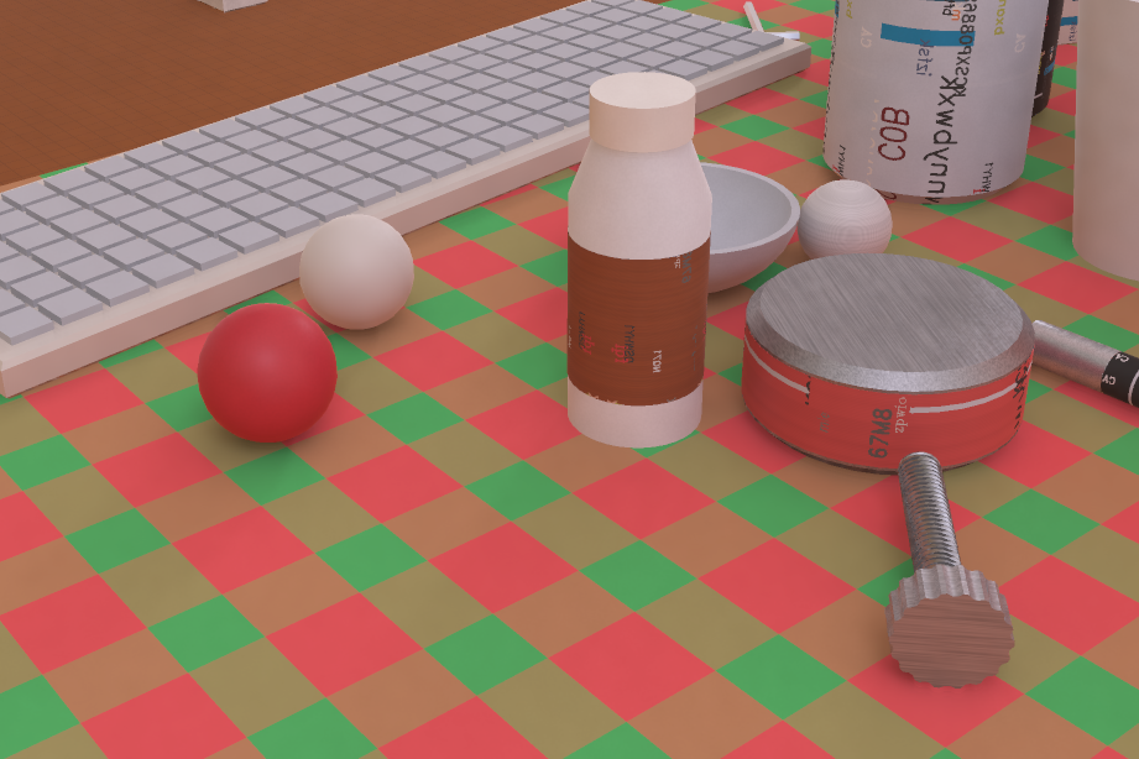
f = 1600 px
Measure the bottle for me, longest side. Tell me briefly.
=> Around 11.3cm, longest side.
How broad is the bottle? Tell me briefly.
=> Approximately 4.1cm.
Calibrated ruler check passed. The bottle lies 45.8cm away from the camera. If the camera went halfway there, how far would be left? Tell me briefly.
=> Going by the figure you gave, it's 22.9cm.
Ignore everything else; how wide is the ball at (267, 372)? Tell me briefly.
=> 4.1cm wide.
